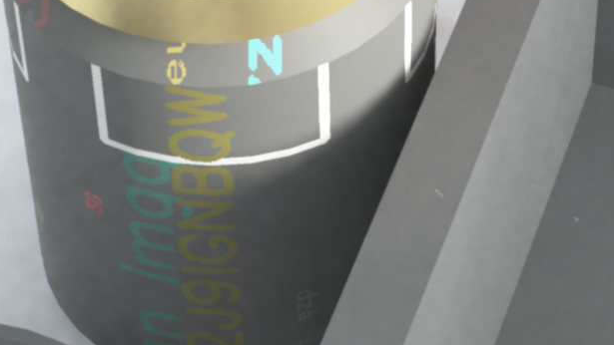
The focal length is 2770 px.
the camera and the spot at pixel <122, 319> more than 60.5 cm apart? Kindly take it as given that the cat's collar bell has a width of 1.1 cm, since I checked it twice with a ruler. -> no
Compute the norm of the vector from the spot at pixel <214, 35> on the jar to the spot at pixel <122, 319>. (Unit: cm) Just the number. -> 7.9
